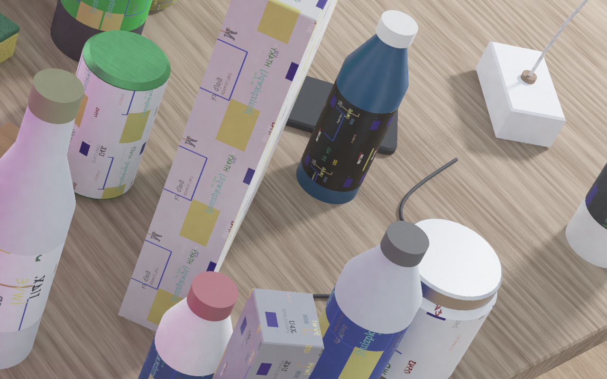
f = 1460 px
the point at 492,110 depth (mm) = 1367
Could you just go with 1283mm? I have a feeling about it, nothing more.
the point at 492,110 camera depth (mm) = 1367
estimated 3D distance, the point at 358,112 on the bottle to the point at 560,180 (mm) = 276
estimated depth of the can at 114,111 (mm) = 1064
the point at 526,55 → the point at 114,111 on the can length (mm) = 491
